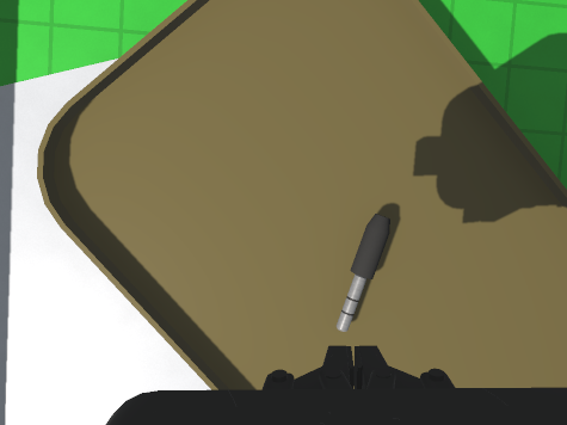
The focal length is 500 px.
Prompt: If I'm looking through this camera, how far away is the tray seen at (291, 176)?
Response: 25.4 centimeters

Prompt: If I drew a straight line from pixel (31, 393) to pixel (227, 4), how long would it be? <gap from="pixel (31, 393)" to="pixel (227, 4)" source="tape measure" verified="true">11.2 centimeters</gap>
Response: 11.2 centimeters

